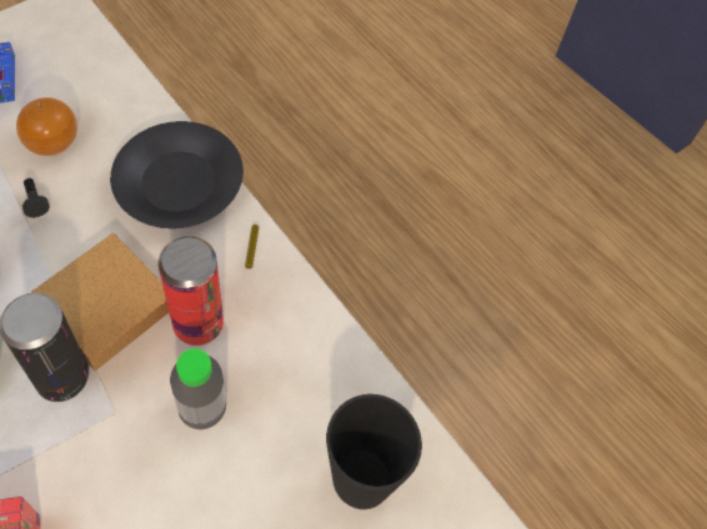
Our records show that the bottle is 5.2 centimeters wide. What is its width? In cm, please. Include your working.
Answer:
True span = 5.2 cm (given)
So the width is 5.2 cm.
